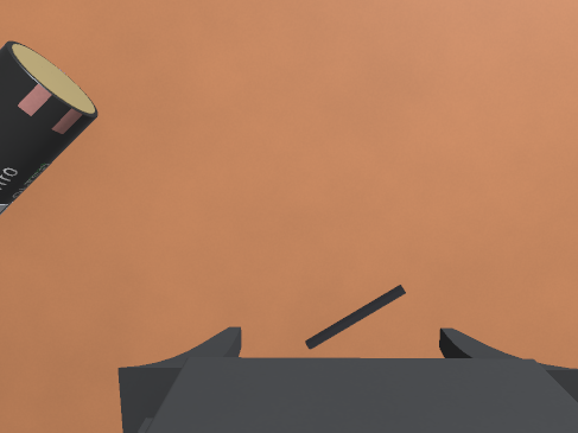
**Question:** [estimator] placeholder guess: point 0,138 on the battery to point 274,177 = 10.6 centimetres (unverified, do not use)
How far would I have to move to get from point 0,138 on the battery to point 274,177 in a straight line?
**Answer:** 8.8 centimetres

